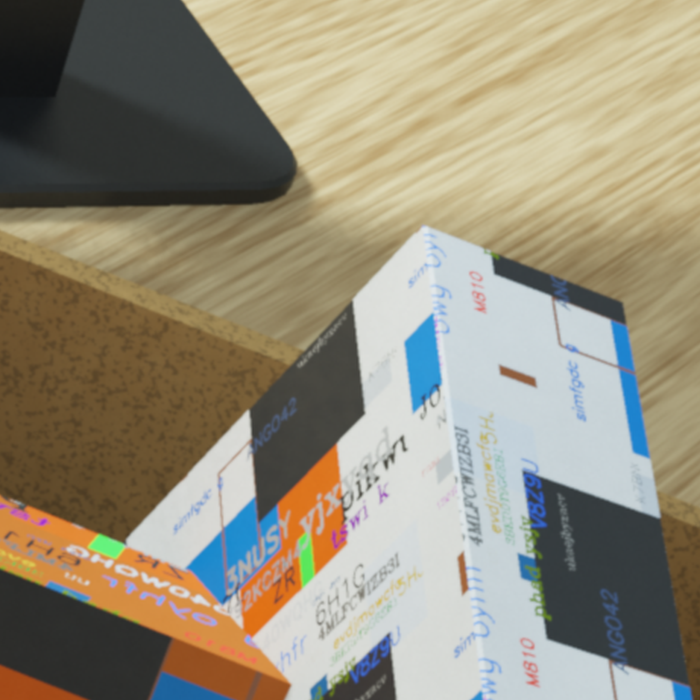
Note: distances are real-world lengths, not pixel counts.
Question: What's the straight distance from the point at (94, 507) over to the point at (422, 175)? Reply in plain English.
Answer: About 345 mm, straight-line.

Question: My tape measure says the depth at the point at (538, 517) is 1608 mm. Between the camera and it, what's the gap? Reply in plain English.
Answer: I'll go with the given 1608 mm.

